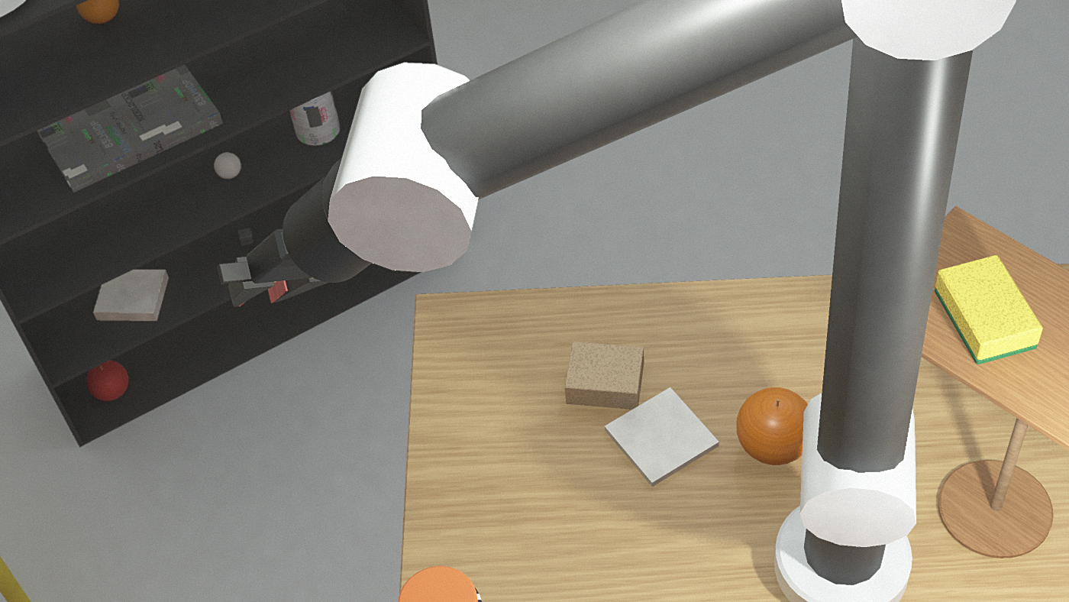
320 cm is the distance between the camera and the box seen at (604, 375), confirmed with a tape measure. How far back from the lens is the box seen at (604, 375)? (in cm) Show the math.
Distance ≈ 320.0 cm, as given
There's nothing to calculate: the depth is 320.0 cm.
